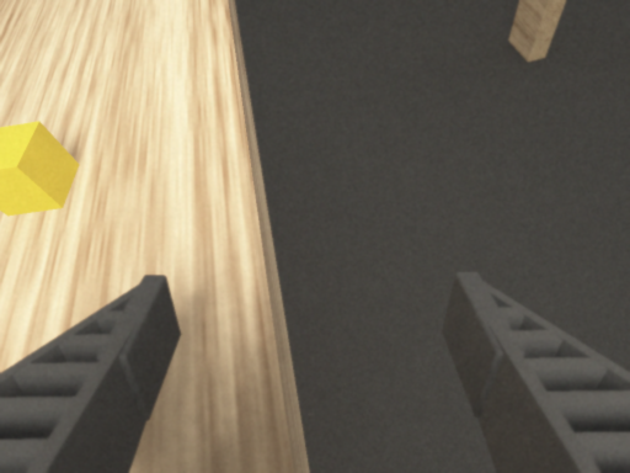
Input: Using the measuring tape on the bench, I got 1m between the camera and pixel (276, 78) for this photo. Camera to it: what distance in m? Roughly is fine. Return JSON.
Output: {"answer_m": 1}
